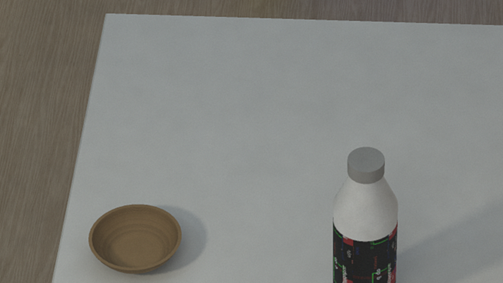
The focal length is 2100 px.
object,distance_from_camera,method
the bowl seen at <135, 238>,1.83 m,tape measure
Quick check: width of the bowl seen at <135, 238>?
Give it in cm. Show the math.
Distance = 183.0 cm, as given
Edge pixels: (88, 239), (181, 239)
Apparent size = 181 - 88 = 93 px
Actual size = distance × apparent size / focal length = 183.0 × 93 / 2100 = 8.1 cm
